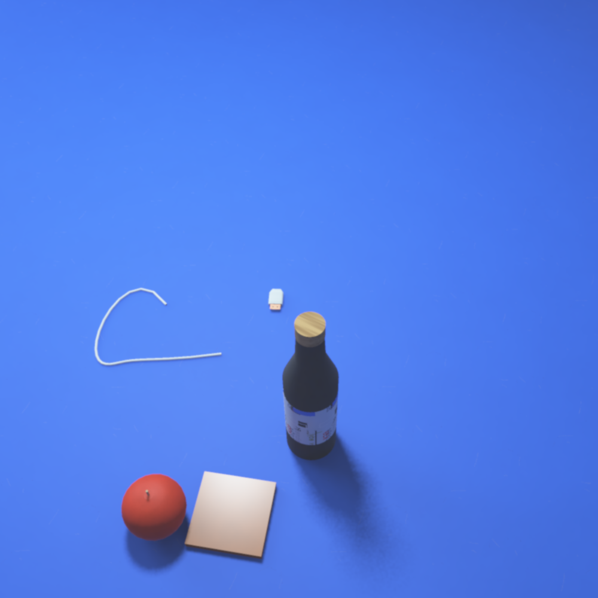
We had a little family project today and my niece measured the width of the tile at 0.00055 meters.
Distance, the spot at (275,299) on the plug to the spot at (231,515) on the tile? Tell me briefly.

Roughly 0.31 meters in a straight line.

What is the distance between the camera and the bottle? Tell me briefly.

Somewhere near 0.69 meters.

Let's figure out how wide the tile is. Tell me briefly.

It looks closer to 0.09 meters, so I'd double-check that 0.00055 meters.

